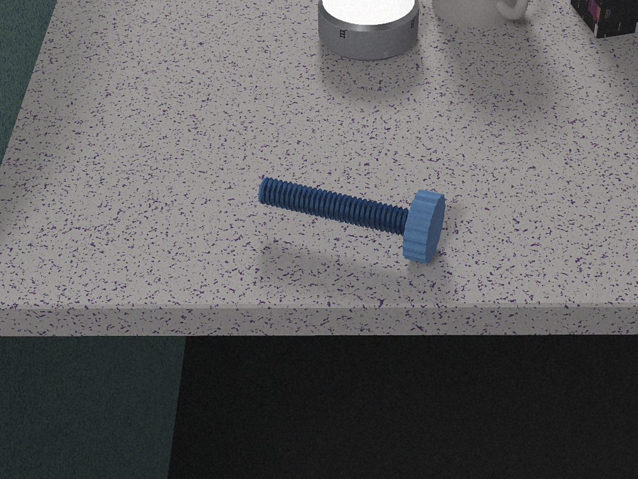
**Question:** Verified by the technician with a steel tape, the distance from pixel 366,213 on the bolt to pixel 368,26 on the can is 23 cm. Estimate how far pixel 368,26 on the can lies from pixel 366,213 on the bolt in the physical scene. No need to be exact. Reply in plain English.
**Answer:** 23 cm

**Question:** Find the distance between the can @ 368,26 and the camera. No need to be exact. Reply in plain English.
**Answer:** The camera is 98 cm from the can @ 368,26.

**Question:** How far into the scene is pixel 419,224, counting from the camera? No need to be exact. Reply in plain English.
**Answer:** The camera is 79 cm from pixel 419,224.

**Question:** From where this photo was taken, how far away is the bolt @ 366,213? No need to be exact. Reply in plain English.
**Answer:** It's 81 cm away.

